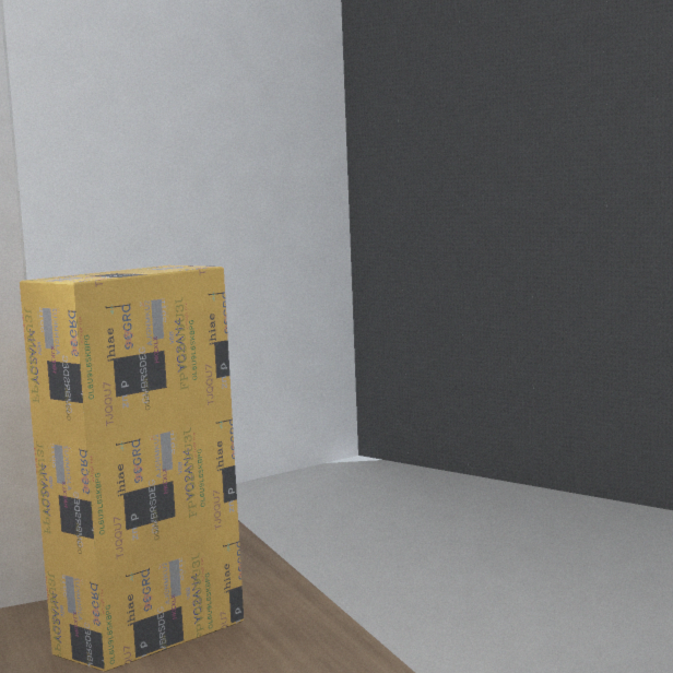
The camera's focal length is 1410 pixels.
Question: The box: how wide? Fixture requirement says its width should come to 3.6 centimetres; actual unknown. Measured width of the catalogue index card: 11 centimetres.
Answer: Approx. 9.7 centimetres

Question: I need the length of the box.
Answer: Approx. 17.8 centimetres

